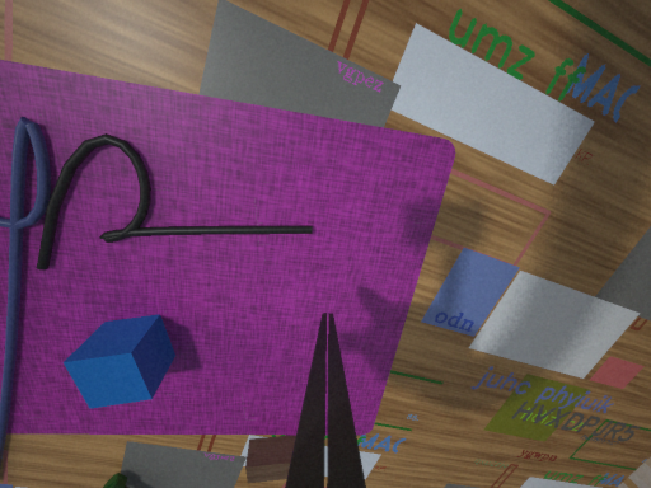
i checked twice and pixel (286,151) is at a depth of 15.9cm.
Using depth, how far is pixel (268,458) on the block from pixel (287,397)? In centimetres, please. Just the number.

5.2

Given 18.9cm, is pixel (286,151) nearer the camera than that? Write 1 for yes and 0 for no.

1

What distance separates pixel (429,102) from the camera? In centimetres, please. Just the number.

15.8

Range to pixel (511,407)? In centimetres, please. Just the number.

26.2

